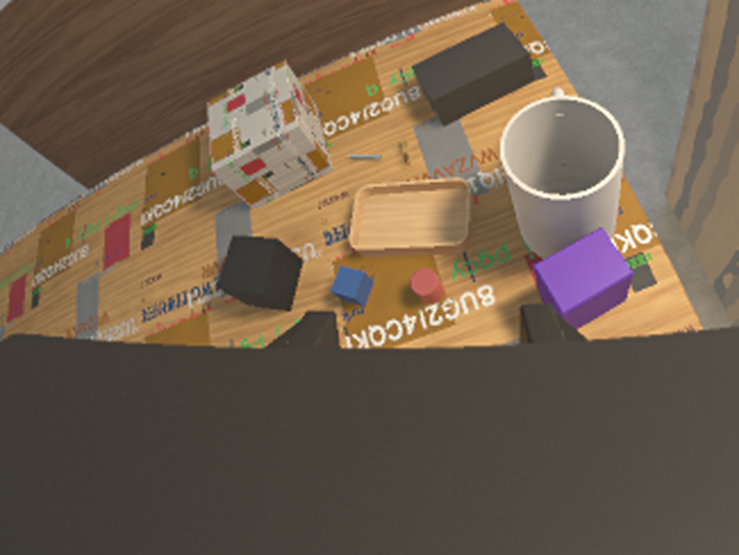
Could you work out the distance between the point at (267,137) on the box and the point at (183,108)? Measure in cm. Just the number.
55.5
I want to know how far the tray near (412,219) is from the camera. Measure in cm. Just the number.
47.3
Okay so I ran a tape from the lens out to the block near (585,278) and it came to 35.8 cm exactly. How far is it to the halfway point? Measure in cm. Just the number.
17.9
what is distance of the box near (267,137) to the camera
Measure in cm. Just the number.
50.6
